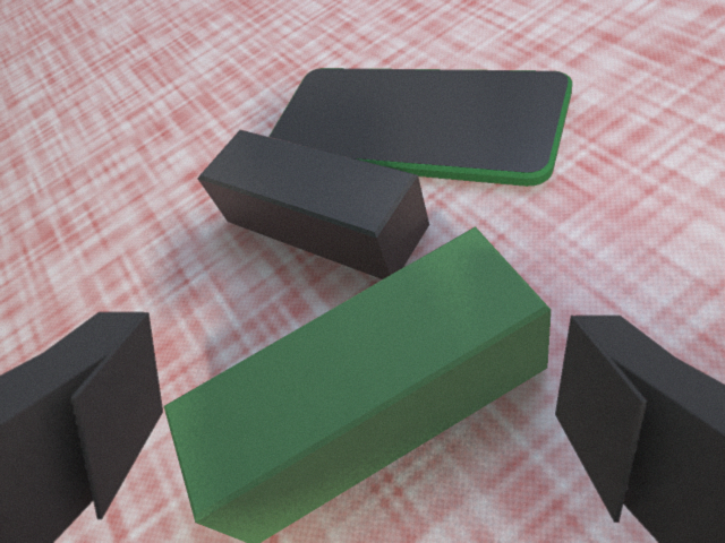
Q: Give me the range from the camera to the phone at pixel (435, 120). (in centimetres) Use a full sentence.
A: The scene depth at the phone at pixel (435, 120) is 26.7 cm.
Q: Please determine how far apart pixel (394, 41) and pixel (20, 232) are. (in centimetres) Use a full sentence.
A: In the real scene, pixel (394, 41) and pixel (20, 232) are separated by 24.3 cm, point to point.
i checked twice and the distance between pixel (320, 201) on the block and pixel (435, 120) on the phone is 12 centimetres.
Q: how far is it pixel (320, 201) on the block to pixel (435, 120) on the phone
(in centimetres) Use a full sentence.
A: In the real scene, pixel (320, 201) on the block and pixel (435, 120) on the phone are separated by 12 cm, point to point.
